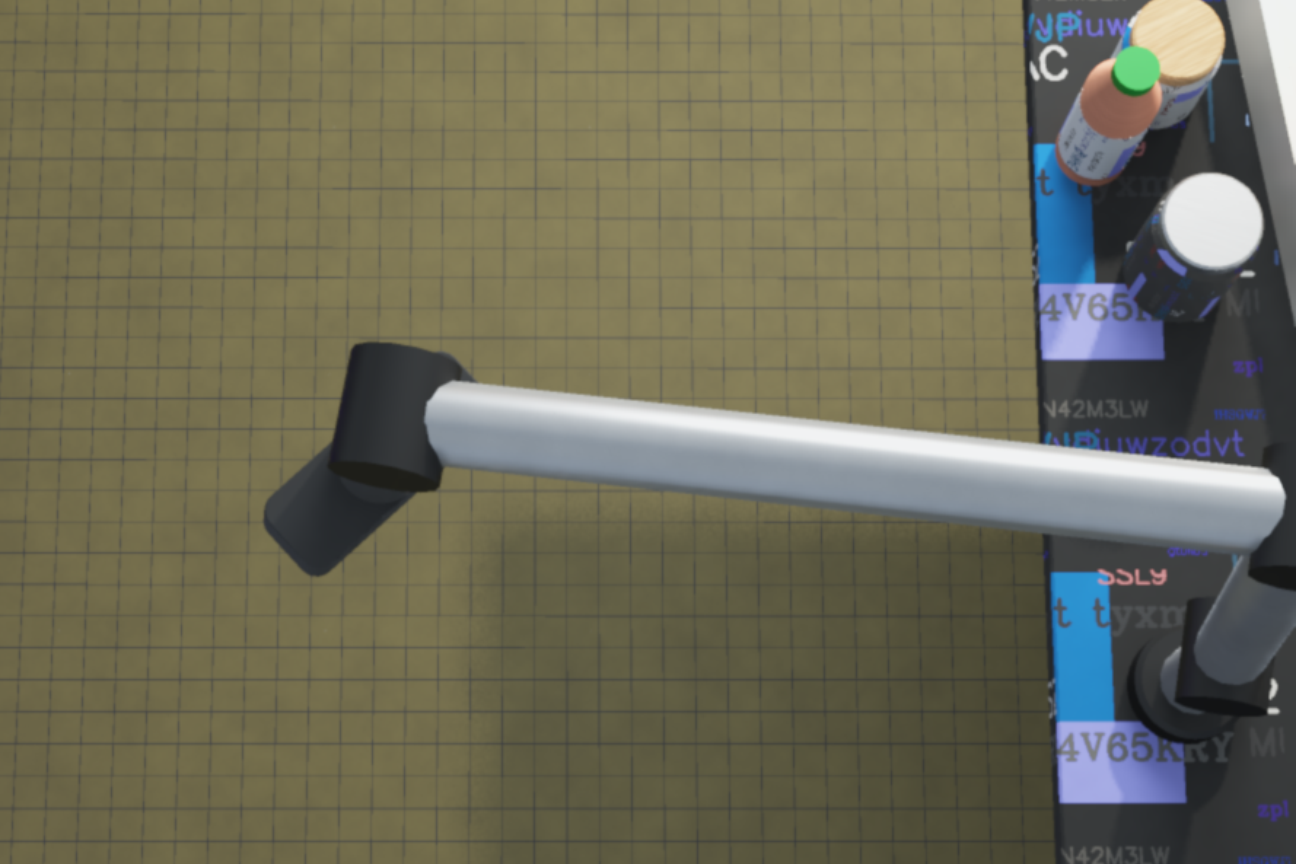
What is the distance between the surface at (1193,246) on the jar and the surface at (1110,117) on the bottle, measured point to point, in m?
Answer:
0.1 m
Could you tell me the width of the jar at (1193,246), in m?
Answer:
0.07 m
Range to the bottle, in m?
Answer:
1.9 m
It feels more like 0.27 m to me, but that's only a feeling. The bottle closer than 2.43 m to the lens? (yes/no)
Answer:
yes
